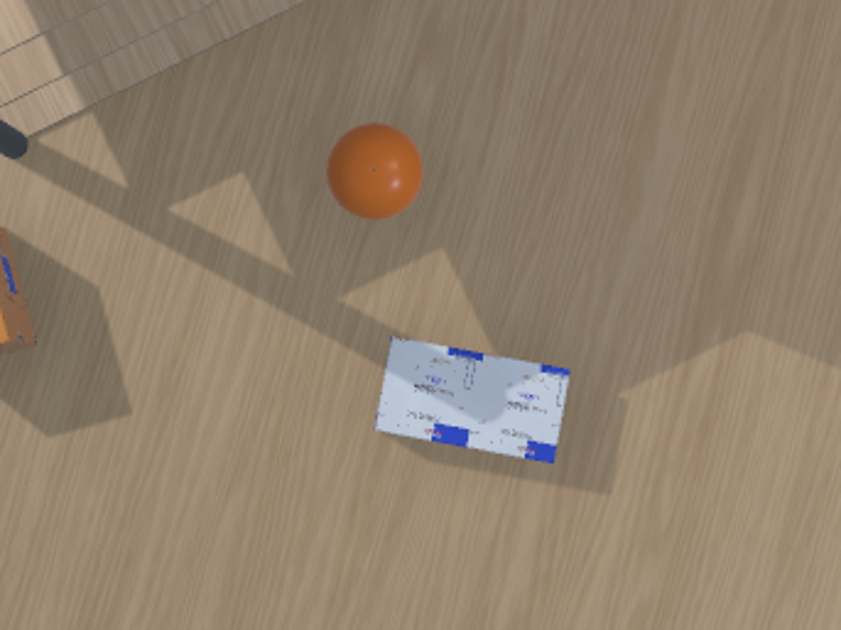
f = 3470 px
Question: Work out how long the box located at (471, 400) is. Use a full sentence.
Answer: The true length of the box located at (471, 400), not its pixel size, is 0.13 m.

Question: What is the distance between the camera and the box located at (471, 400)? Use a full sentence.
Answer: The camera is separated from the box located at (471, 400) by 2.5 m.

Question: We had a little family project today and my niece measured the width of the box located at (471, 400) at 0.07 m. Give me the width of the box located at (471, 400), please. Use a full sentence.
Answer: The box located at (471, 400) has a width of 0.07 m.

